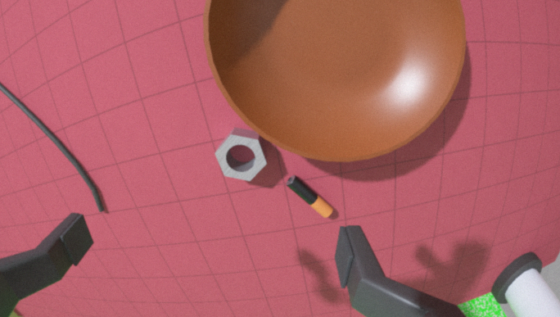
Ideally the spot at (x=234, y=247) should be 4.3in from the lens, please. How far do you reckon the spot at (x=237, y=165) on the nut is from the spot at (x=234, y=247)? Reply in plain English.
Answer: Around 3.5in, point to point.
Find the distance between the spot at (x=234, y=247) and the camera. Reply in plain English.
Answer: Looks like 9.7in.
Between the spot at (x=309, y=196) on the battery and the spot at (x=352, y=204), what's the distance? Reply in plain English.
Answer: My estimate is 1.7in.
